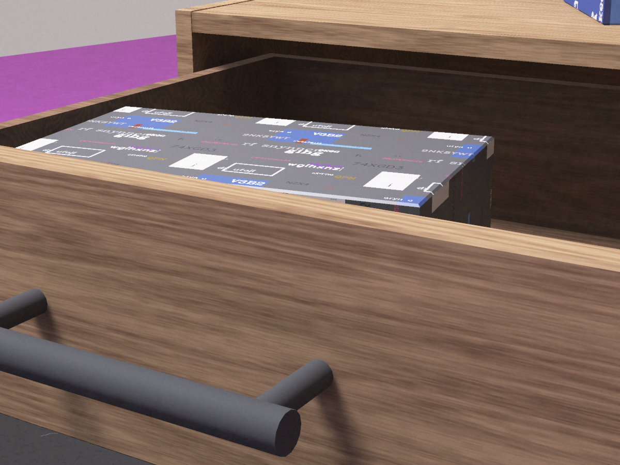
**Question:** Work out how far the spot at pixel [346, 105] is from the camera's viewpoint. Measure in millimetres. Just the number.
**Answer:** 566

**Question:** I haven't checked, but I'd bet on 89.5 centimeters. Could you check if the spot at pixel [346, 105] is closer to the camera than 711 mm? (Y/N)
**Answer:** Y.

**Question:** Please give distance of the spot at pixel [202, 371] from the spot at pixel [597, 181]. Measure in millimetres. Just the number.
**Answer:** 262

